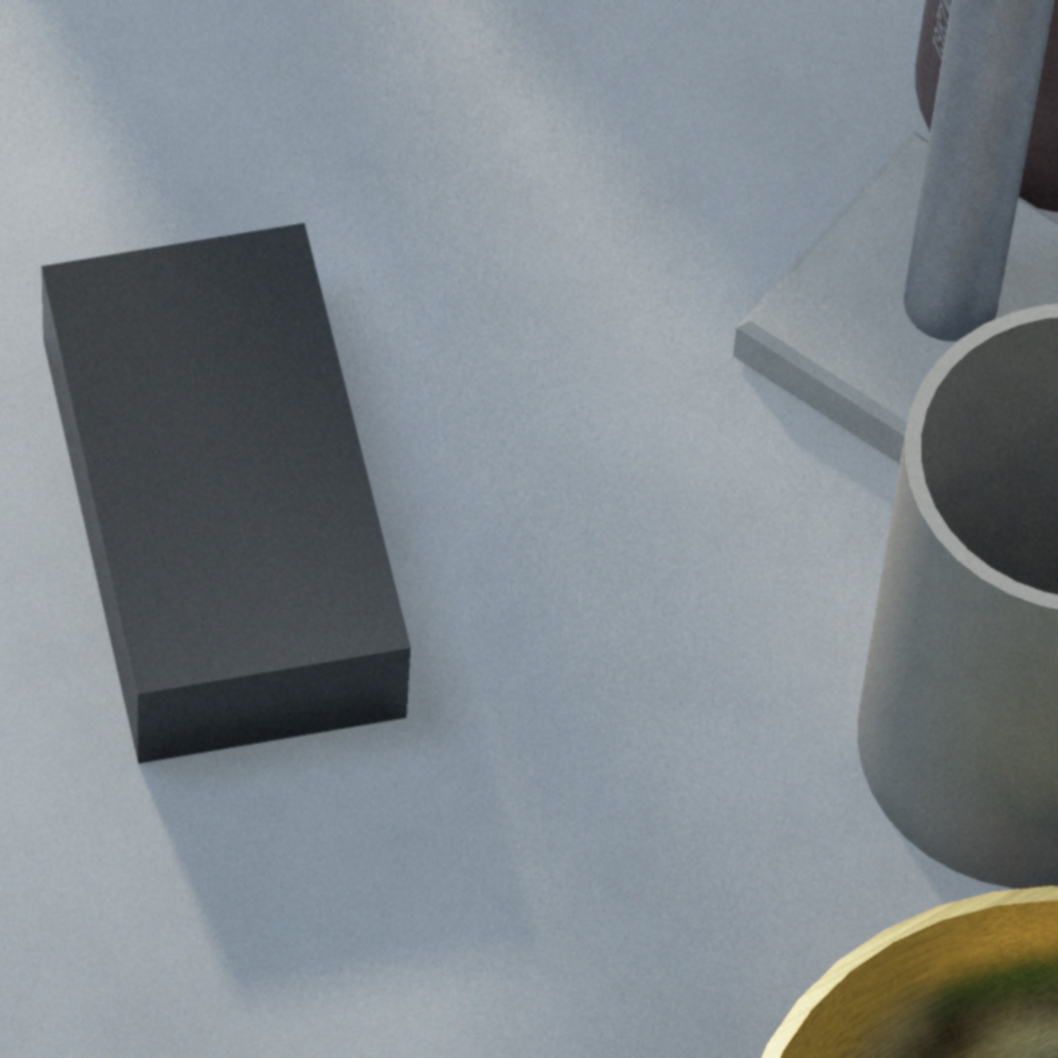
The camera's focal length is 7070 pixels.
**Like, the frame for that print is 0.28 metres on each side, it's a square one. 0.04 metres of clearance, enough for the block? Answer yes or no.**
no

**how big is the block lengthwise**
Looks like 0.11 metres.

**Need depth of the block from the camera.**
1.43 metres from the camera.

